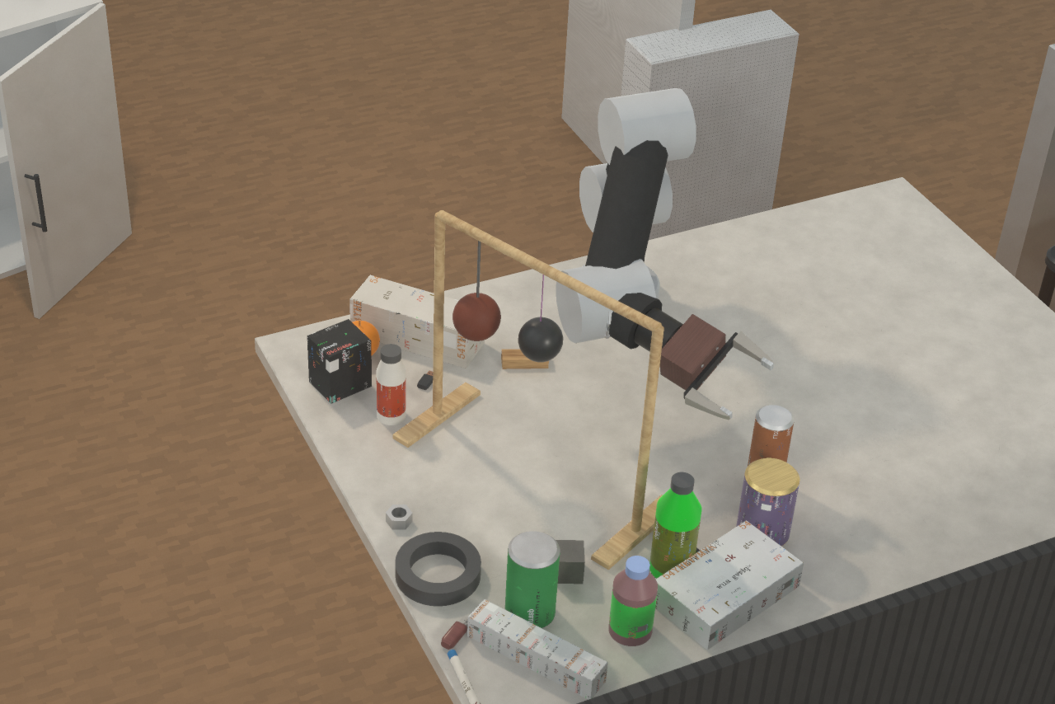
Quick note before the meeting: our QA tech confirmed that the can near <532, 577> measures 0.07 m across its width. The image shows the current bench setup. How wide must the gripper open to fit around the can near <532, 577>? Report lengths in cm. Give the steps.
True size ≈ 7.0 cm (given)
No estimate is needed, so the answer is 7.0 cm.
